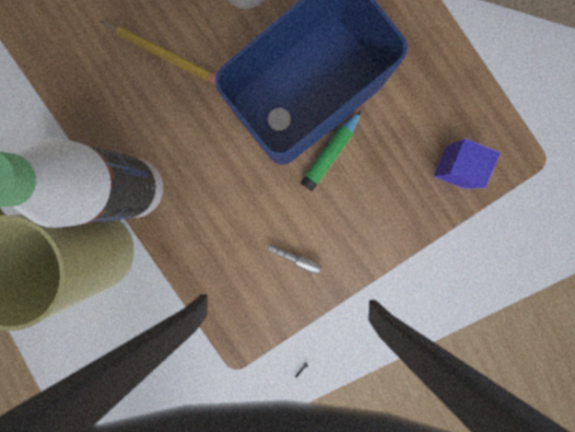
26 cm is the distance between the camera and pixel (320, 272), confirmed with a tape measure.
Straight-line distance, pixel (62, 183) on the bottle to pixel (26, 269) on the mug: 12.5 cm.
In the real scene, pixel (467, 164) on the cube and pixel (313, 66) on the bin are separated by 14.2 cm, point to point.
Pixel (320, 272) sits 26 cm from the camera.
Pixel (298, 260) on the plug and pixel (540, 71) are 24.9 cm apart.
